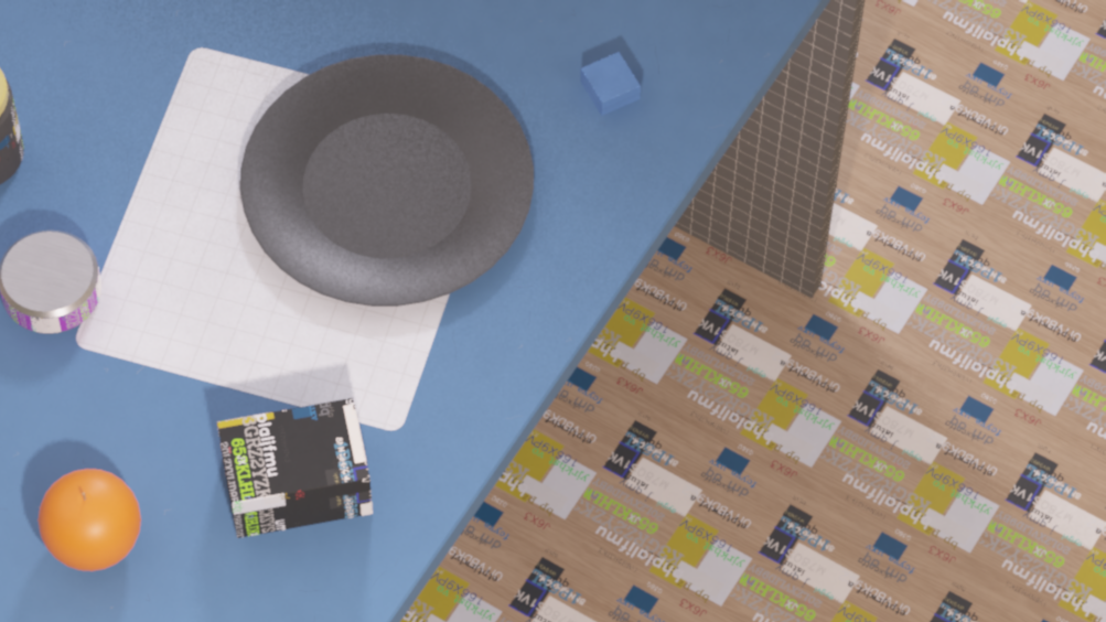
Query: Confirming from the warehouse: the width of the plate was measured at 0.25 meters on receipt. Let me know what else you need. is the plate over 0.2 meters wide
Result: yes
